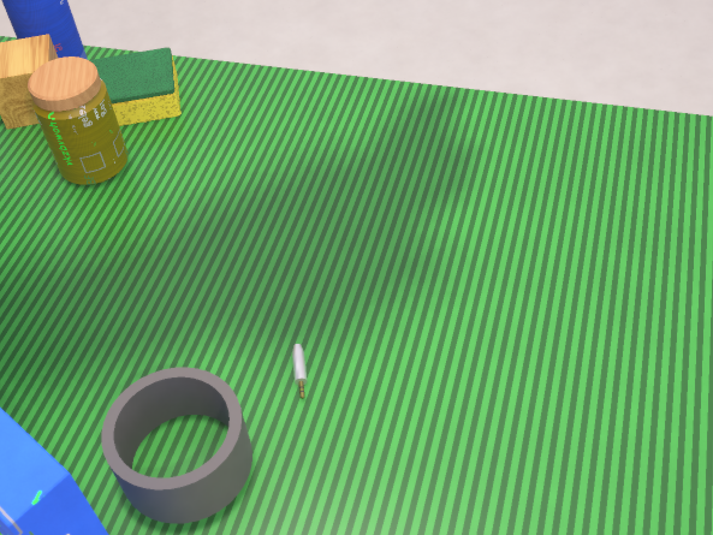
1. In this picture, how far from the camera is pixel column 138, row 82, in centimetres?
84.7
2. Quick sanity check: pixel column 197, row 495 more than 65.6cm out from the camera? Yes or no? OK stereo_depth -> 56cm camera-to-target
No
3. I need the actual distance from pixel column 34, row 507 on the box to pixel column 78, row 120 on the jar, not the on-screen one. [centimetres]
41.8
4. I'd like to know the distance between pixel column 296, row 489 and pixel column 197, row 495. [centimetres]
6.9
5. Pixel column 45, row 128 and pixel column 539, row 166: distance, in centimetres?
42.4
